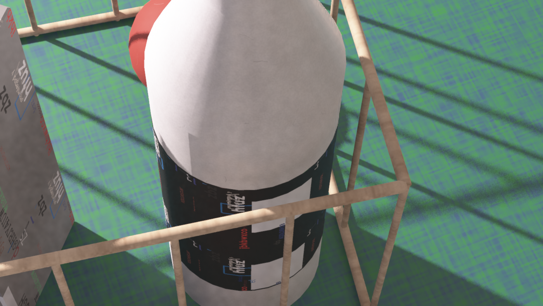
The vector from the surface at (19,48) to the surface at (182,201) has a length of 9 centimeters.
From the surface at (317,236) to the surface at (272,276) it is 3 centimeters.
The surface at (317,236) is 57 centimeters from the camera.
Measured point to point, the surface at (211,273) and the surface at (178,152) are 11 centimeters apart.
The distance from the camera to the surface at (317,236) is 57 centimeters.
